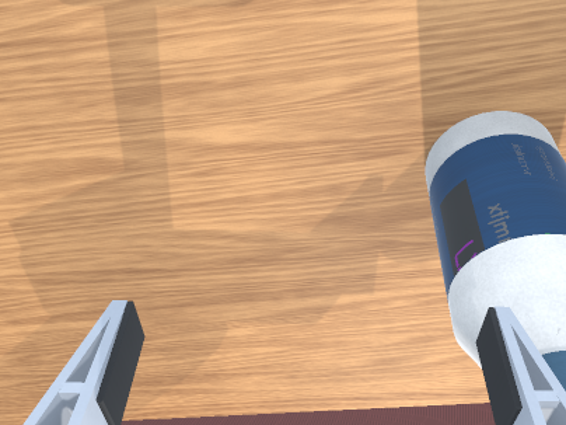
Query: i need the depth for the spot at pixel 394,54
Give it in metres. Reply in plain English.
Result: The camera sees the spot at pixel 394,54 at a depth of 0.185m.
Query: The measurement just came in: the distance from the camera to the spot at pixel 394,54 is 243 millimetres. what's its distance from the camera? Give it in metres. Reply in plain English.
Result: In camera coordinates, the spot at pixel 394,54 has a depth of 0.243m.
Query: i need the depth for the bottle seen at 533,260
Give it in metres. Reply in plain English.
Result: The distance between the lens and the bottle seen at 533,260 is 0.188m.
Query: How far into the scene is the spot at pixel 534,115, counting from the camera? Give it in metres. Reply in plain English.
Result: The range from the camera to the spot at pixel 534,115 is 0.257m.
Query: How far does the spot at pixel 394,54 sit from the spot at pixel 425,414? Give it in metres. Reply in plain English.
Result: A straight line from the spot at pixel 425,414 to the spot at pixel 394,54 would be 2.711m long.
